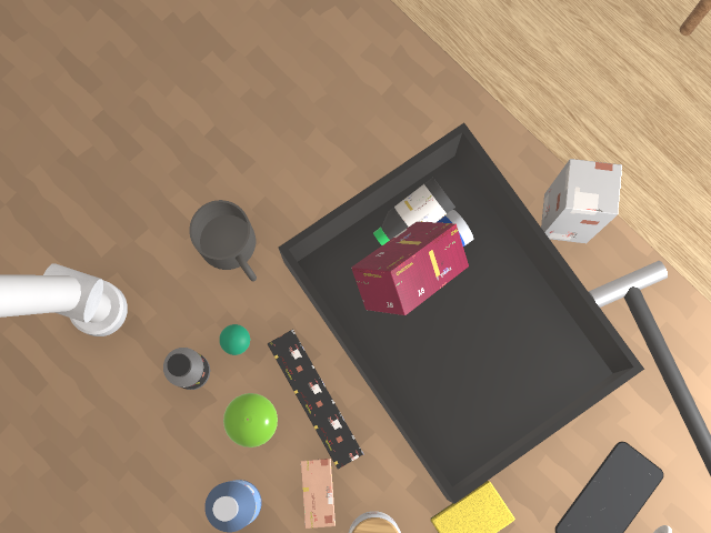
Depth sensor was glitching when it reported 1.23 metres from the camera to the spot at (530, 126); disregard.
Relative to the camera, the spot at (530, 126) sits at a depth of 2.33 metres.
